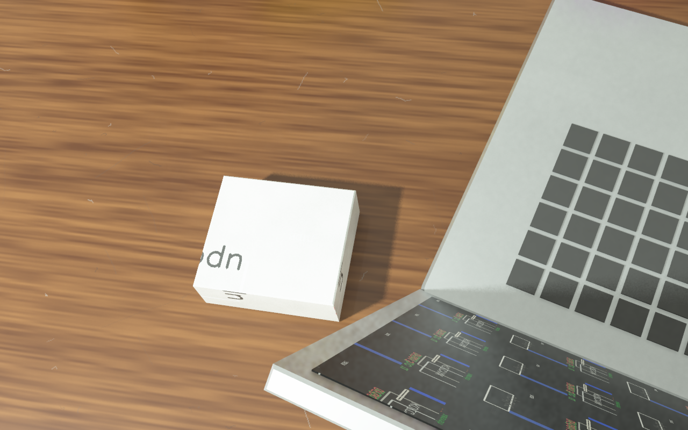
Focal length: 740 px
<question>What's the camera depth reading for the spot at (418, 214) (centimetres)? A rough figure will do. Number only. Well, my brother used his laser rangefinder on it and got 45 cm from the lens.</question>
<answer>45</answer>
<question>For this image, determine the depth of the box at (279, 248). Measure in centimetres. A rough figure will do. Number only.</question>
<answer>42</answer>
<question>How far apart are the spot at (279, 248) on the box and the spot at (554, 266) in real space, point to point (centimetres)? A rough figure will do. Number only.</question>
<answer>15</answer>
